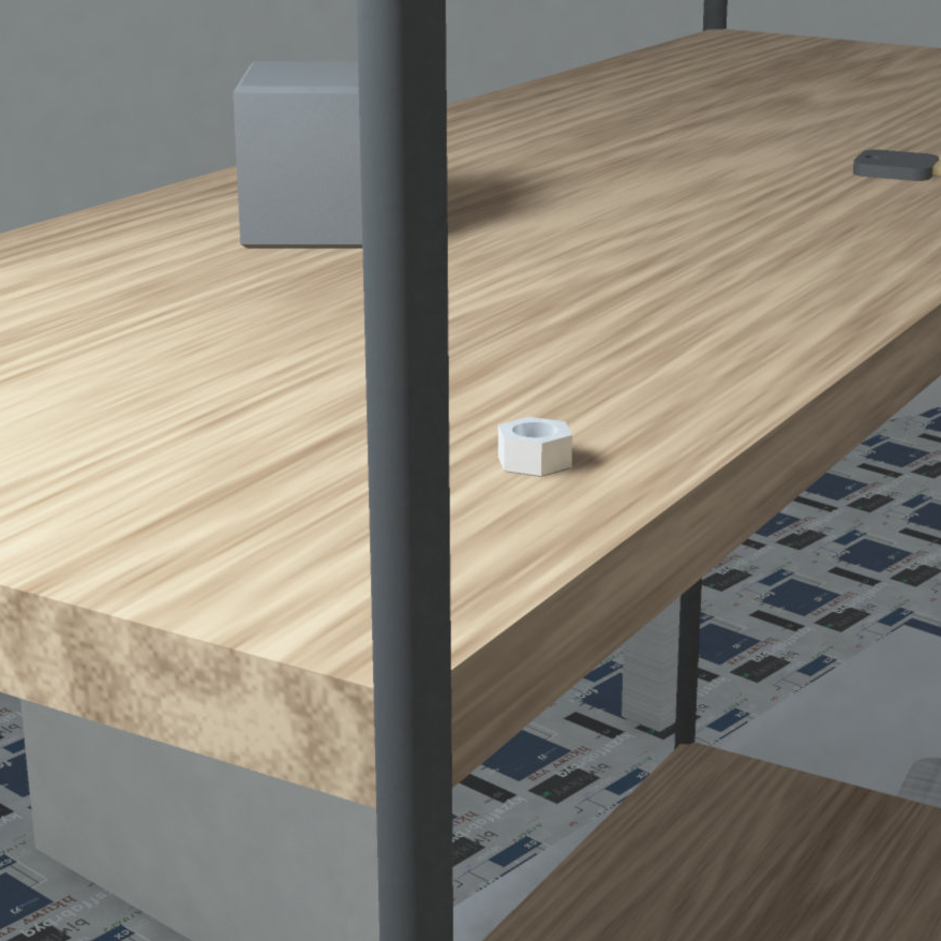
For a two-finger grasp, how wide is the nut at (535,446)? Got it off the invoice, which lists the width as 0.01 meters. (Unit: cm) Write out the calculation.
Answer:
True span ≈ 1.0 cm, as given
Answer: 1.0 cm
